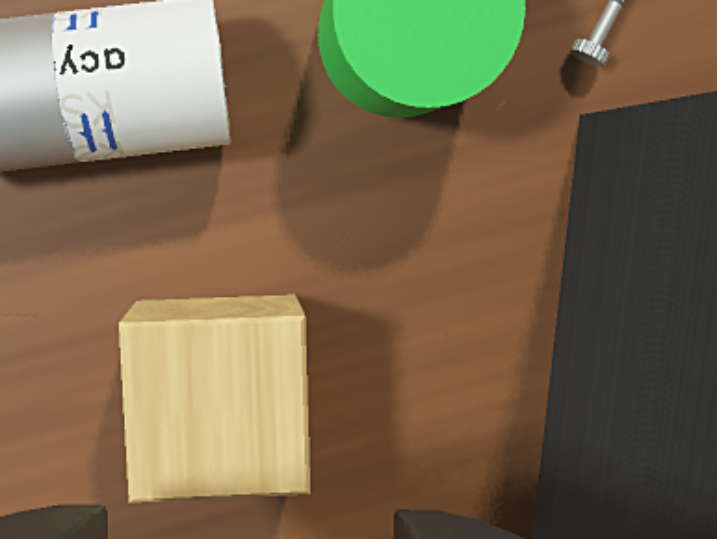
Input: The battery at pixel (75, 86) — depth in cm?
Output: Approximately 16.4 cm
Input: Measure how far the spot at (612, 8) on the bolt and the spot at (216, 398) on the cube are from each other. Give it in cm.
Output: Approximately 10.5 cm
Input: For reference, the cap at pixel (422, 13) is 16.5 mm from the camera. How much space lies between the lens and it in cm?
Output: About 16.5 cm, going by the photo. Is 16.5 mm a typo?
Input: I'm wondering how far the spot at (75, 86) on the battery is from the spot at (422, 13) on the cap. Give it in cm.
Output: Approximately 5.8 cm
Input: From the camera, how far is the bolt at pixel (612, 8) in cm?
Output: Approximately 19.4 cm
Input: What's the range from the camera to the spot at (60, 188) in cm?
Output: Approximately 19 cm
